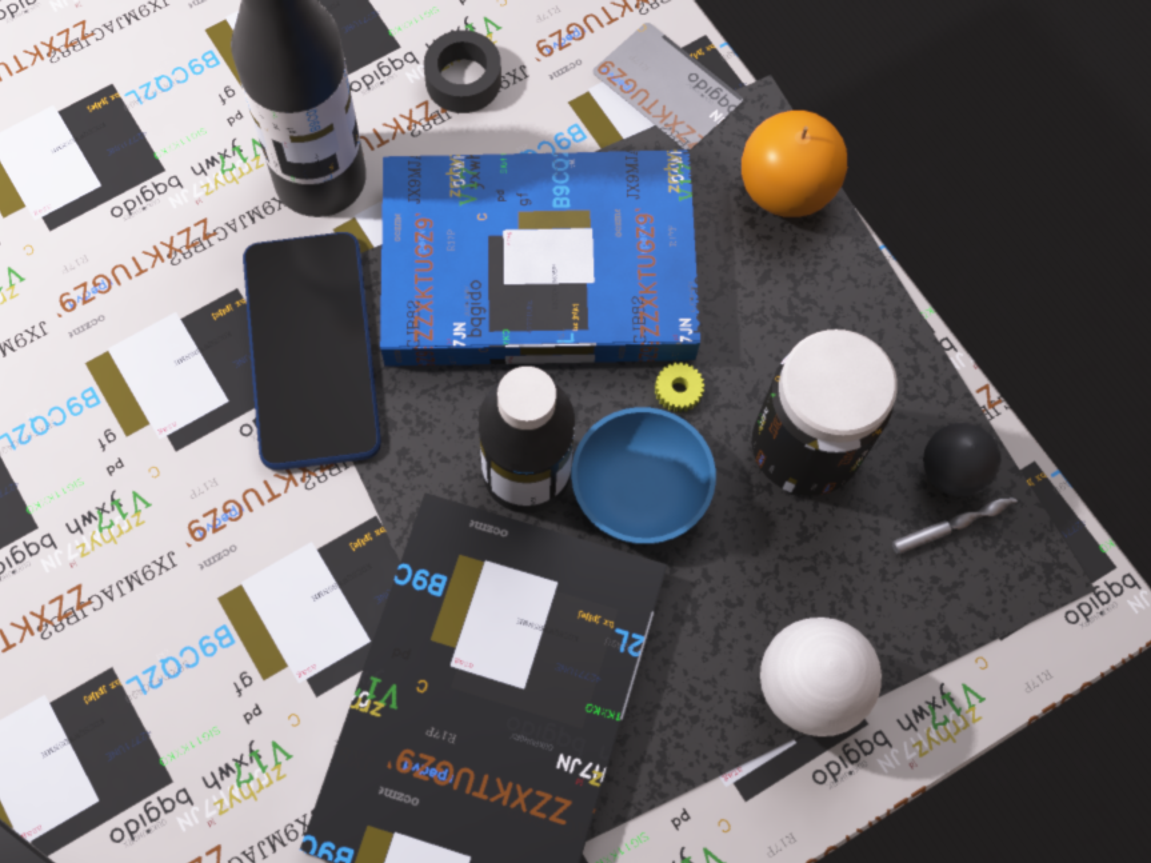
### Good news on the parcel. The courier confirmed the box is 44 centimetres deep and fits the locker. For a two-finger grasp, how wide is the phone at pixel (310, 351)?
7.3 centimetres

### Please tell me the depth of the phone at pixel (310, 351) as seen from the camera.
87.3 centimetres

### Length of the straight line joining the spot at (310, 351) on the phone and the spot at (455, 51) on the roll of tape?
22.9 centimetres

